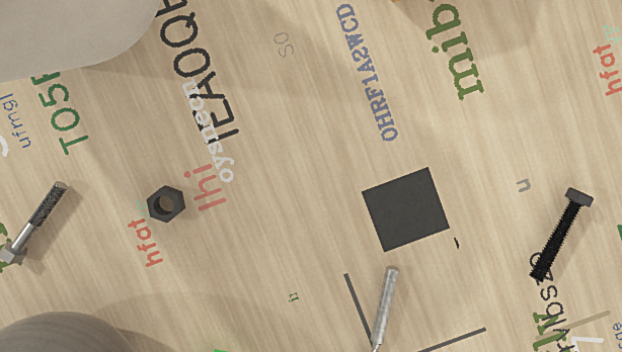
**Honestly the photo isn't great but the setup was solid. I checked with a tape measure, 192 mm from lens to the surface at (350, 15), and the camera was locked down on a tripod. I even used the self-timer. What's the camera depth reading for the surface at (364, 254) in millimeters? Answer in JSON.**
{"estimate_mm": 210}

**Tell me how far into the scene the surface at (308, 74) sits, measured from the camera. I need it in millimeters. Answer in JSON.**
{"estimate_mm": 197}

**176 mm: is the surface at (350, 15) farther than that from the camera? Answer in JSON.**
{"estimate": true}

